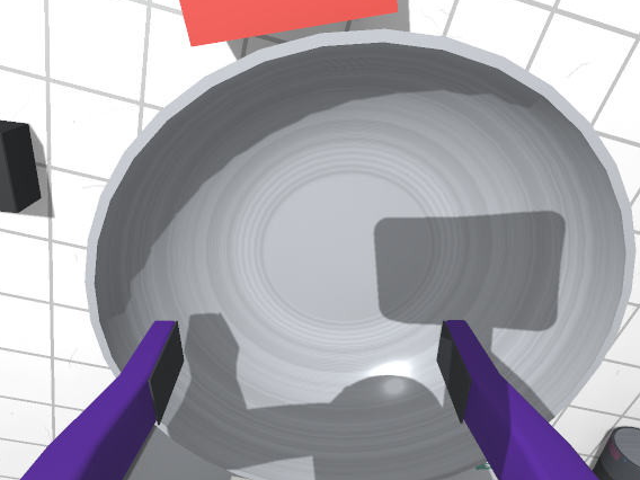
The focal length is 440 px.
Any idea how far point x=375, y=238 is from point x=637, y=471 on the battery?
About 0.193m
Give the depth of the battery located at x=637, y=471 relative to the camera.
About 0.231m
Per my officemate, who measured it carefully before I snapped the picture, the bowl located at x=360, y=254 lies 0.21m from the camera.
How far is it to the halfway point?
0.105m
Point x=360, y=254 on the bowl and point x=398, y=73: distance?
About 0.089m
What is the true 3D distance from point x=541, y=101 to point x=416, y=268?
About 0.102m
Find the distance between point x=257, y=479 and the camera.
About 0.196m
